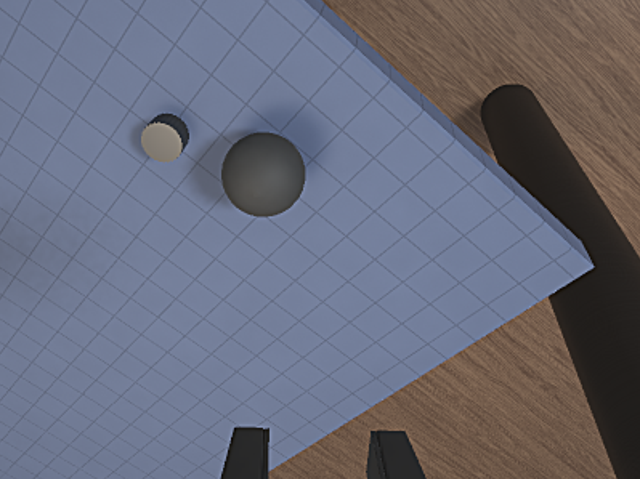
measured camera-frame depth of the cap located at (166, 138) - 29.4cm
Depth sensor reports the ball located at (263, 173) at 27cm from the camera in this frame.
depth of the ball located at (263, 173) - 27cm
